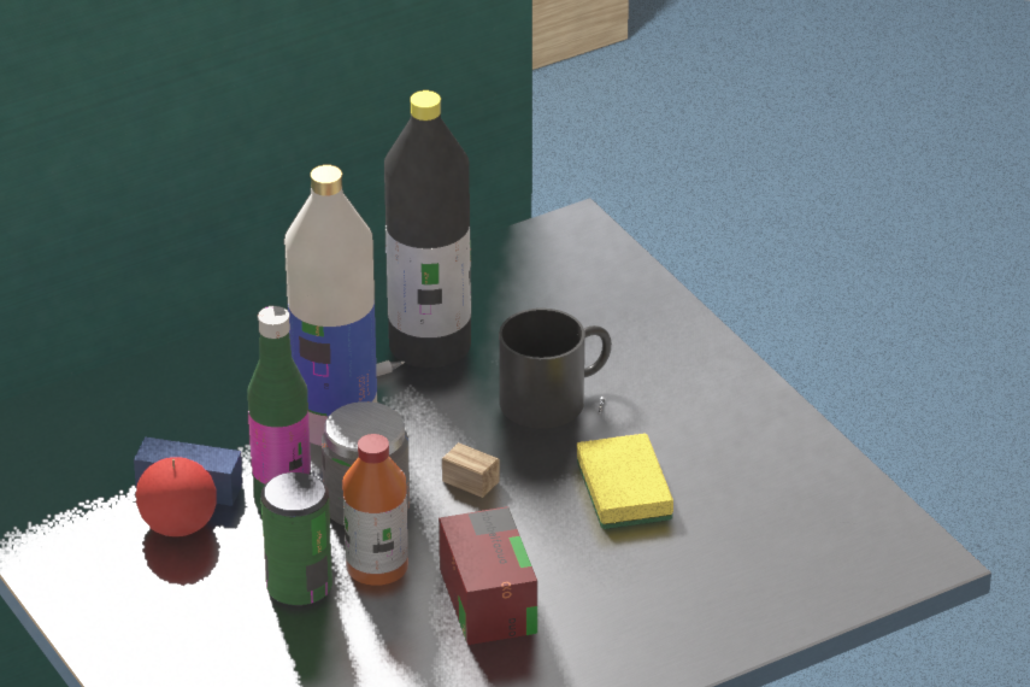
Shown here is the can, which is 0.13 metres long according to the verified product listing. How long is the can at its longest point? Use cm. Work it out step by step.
Real size = 13.0 cm (as stated)
No estimate is needed, so the answer is 13.0 cm.
